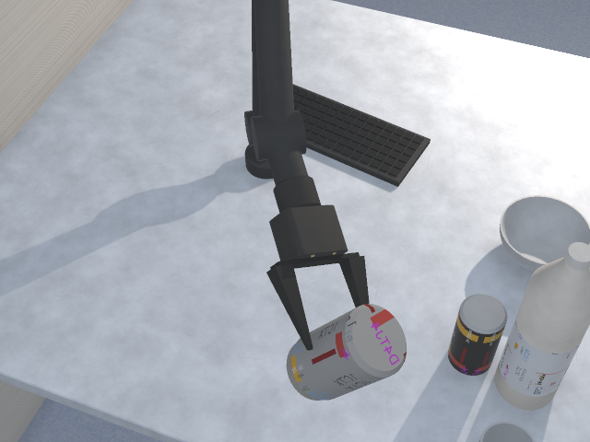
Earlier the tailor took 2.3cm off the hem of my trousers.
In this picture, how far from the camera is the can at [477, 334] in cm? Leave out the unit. 112.9
